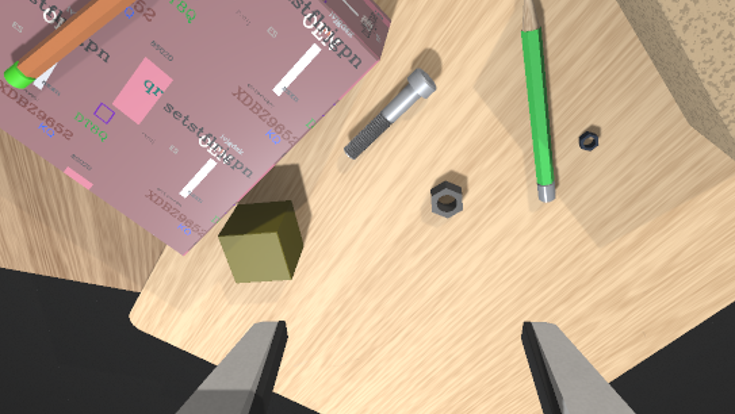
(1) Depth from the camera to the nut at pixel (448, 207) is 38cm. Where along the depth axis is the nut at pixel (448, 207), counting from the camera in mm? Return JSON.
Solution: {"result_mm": 380}
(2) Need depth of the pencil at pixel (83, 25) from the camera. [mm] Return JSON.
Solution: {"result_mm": 226}
